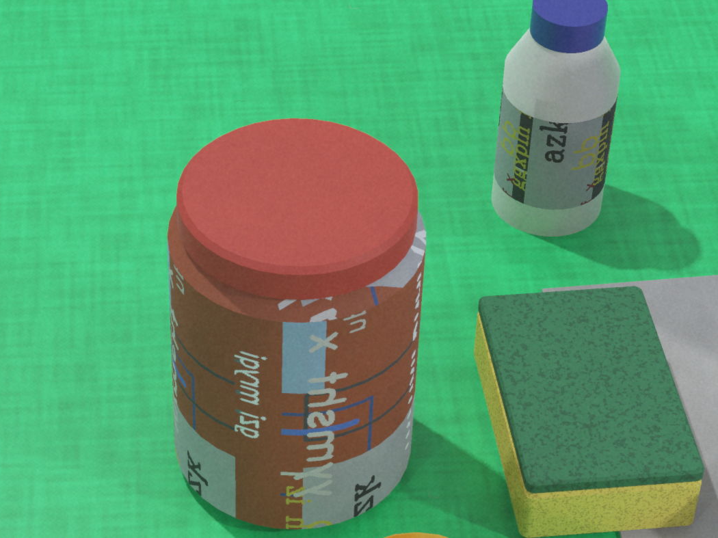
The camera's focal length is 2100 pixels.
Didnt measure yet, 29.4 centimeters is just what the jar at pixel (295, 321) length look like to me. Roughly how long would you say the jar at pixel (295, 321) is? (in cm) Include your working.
Distance from the camera ≈ 74.9 cm
Edge pixels: (296, 118), (296, 528)
Apparent span = 528 - 118 = 410 px
Real span = distance from the camera · apparent span / focal length = 74.9 · 410 / 2100 = 14.6 cm
